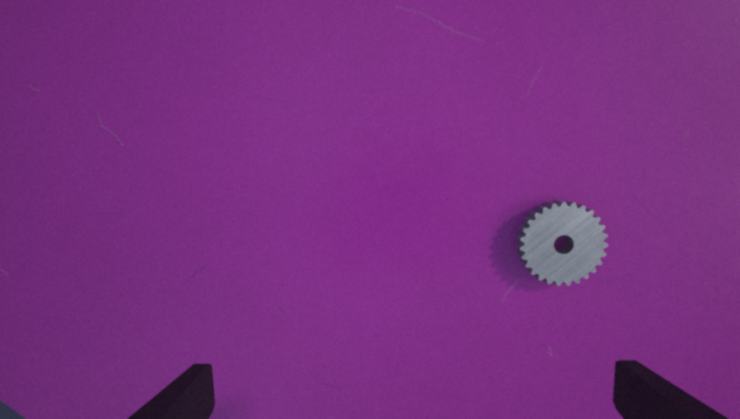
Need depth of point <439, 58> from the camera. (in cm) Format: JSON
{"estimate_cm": 18.3}

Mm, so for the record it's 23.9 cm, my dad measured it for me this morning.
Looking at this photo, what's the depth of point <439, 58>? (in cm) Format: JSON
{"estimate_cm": 23.9}

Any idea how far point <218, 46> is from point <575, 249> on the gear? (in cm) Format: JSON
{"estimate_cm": 23.9}

